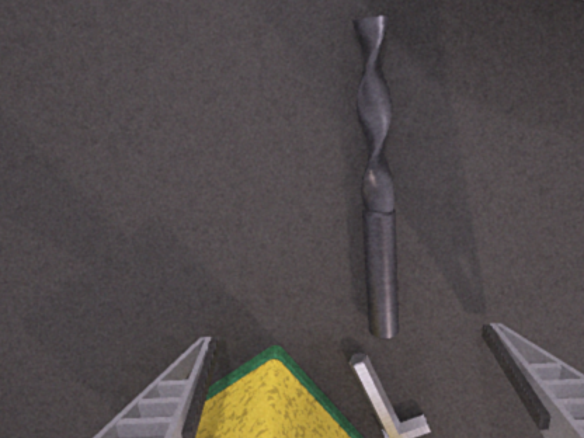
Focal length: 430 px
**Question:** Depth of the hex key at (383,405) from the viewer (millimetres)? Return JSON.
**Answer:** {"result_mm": 141}

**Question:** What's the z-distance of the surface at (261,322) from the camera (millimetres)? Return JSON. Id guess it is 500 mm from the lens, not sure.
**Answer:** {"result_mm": 138}

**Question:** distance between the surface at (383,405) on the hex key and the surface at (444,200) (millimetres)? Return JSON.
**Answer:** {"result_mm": 70}

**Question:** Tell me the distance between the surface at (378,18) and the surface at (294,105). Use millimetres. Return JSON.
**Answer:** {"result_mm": 30}

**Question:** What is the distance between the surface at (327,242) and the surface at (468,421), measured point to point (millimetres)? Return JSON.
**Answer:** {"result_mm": 84}

